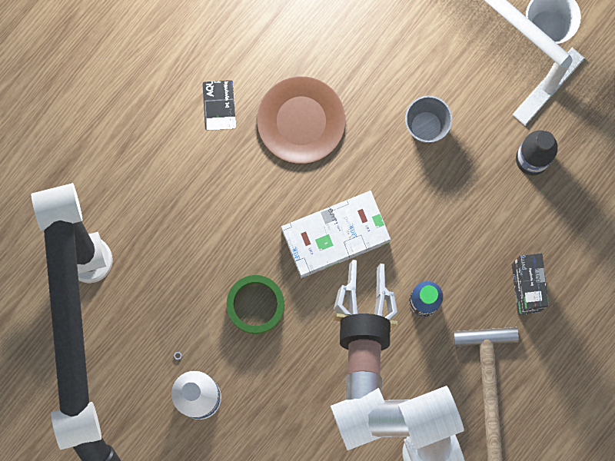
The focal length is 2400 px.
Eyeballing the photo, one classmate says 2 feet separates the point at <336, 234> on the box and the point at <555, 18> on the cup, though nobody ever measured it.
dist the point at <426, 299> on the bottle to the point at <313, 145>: 1.2 feet
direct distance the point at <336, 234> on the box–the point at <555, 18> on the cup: 1.7 feet
